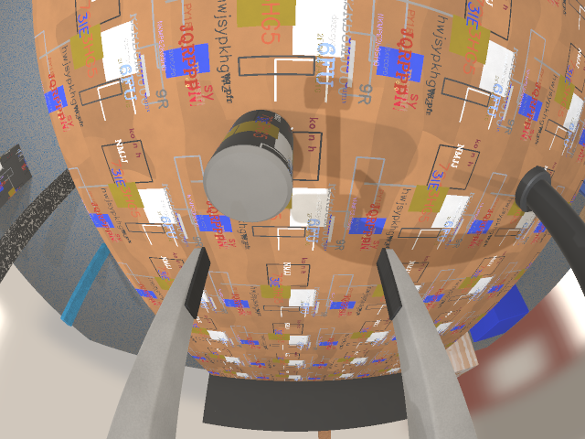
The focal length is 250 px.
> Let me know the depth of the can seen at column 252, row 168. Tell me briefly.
The camera sees the can seen at column 252, row 168 at a depth of 18 centimeters.
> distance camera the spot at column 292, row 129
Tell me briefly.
The spot at column 292, row 129 has a depth from the camera of 26.9 centimeters.
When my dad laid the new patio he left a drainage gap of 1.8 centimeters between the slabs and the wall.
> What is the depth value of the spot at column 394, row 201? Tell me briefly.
Measured from the camera, the spot at column 394, row 201 is 33.3 centimeters away.
